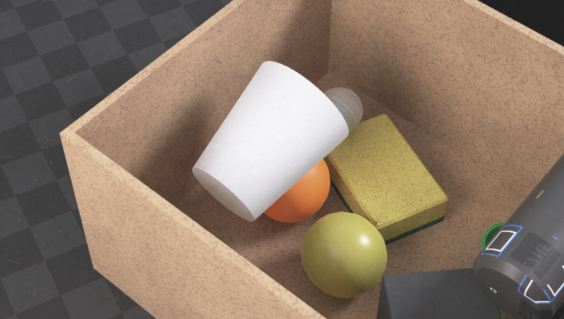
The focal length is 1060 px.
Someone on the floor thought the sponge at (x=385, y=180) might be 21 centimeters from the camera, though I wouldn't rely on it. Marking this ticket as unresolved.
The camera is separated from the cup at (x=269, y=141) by 77.2 centimeters.
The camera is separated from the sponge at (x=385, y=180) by 87.8 centimeters.
